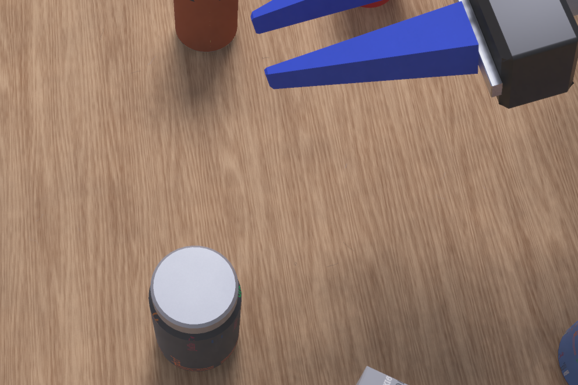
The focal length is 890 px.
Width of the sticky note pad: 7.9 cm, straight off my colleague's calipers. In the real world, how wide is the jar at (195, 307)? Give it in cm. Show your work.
Depth ≈ 56.6 cm
Edges: (150, 308), (240, 308)
Size in pixels = 240 - 150 = 90 px
True size = depth * size in pixels / focal length = 56.6 * 90 / 890 = 5.7 cm
